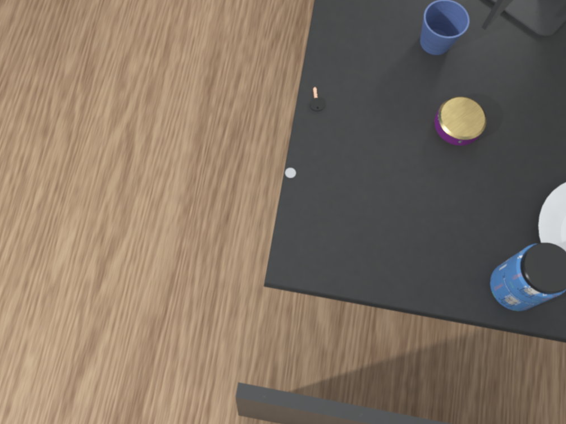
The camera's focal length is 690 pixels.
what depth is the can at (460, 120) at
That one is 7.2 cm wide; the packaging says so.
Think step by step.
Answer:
True size = 7.2 cm (your figure)
Endpoints: (440, 107), (480, 134)
Size in the image = sqrt((480 - 440)^2 + (134 - 107)^2) = 48 px
Distance = focal length * true size / size in the image = 690 * 7.2 / 48 = 103.5 cm
